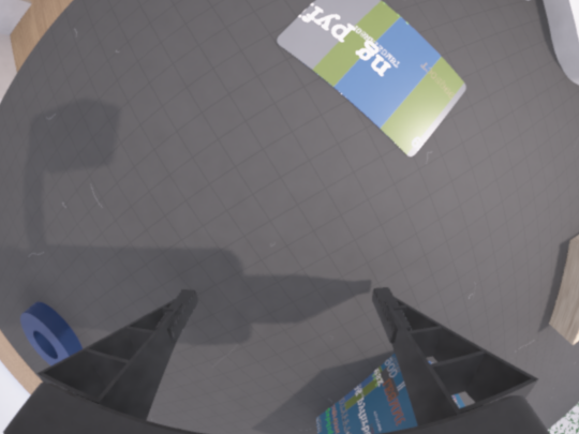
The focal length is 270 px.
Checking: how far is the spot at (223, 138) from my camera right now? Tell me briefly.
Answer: The spot at (223, 138) sits about 5 in away.
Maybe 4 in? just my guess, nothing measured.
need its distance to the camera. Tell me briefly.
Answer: It's roughly 5 in from the lens.
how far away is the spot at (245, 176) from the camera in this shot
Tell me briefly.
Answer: It's 5 in away.
